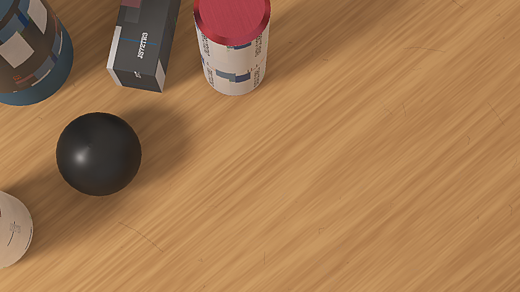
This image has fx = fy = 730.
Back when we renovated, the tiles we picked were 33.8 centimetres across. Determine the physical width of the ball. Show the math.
Depth ≈ 56.2 cm
Opposite edges: (68, 183), (128, 124)
Size in the image = √((128 − 68)² + (183 − 124)²) = 84 px
Real size = depth × size in the image ÷ focal length = 56.2 × 84 ÷ 730 = 6.5 cm
